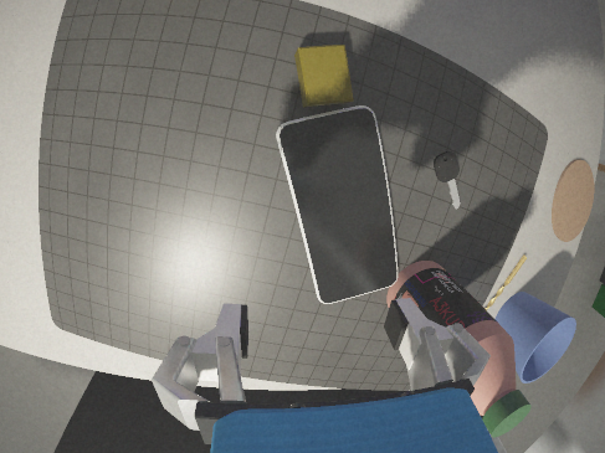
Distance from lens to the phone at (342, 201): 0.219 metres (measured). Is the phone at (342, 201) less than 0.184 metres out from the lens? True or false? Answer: False
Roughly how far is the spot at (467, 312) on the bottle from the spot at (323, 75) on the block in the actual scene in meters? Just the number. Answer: 0.182
